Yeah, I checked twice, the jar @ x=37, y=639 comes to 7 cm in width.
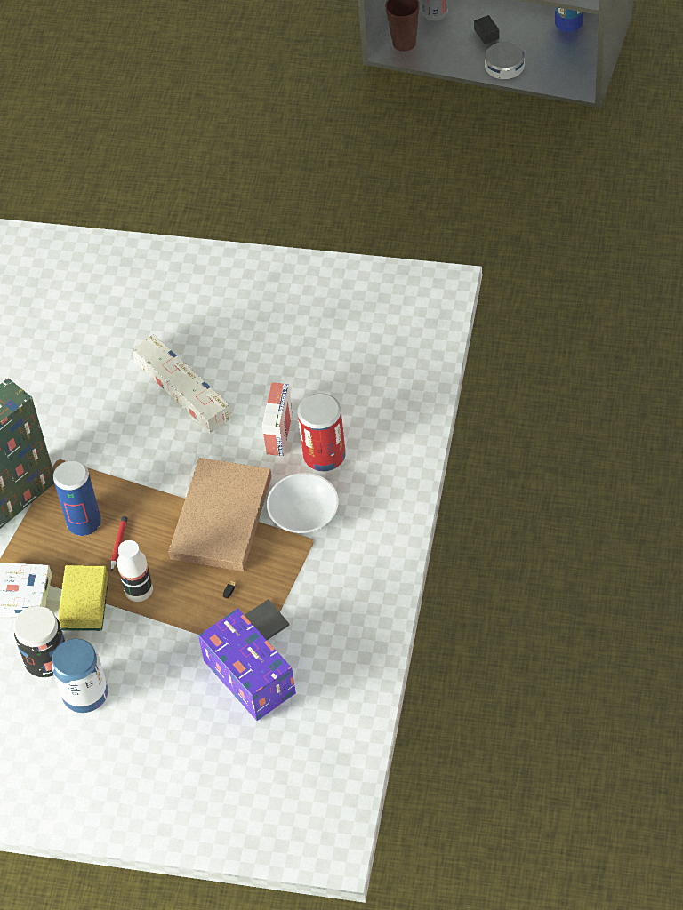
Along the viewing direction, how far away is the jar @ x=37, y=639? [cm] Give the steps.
Real size: about 7.0 cm (as stated)
Edge pixels: (18, 648), (62, 634)
Size in pixels = sqrt((62 - 18)^2 + (648 - 634)^2) = 46 px
Focal length: about 2310 px
Depth = focal length * real size / size in pixels = 2310 * 7.0 / 46 = 351.5 cm
